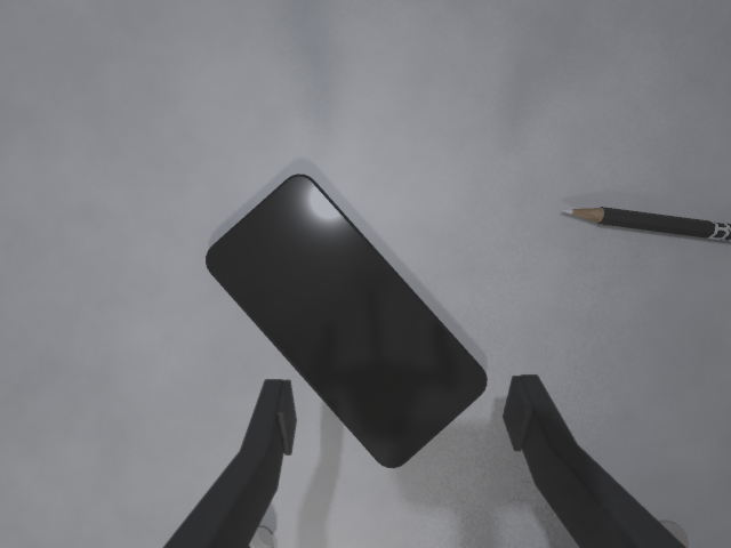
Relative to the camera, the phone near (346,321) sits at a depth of 230mm.
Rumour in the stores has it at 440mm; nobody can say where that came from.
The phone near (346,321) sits 230mm from the camera.
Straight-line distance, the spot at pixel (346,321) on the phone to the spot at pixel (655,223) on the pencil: 175mm.
